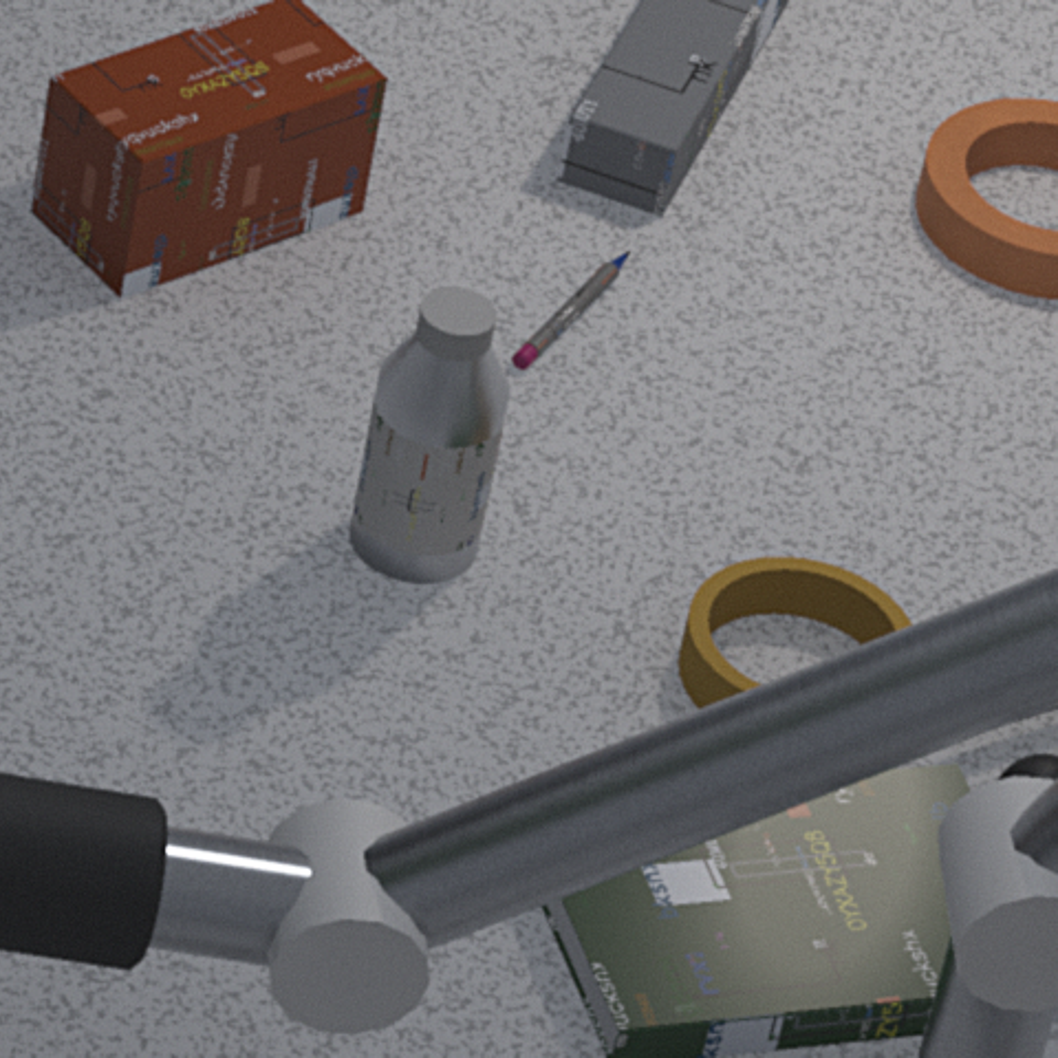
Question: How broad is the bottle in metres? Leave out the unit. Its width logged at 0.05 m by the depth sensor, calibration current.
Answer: 0.05

